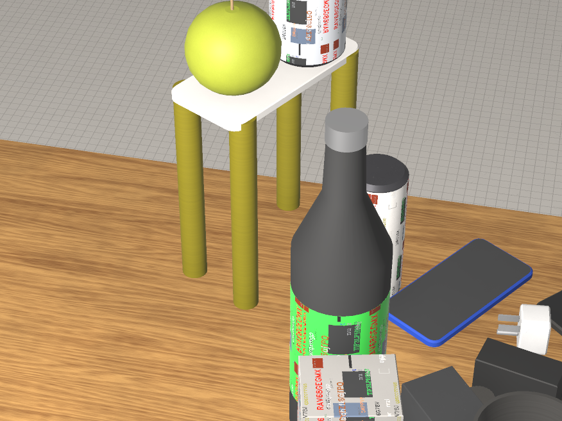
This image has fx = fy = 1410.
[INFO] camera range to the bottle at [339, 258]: 40 in
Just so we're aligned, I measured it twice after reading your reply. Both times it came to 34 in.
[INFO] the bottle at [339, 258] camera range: 34 in
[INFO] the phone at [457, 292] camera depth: 43 in
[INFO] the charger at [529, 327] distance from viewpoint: 40 in
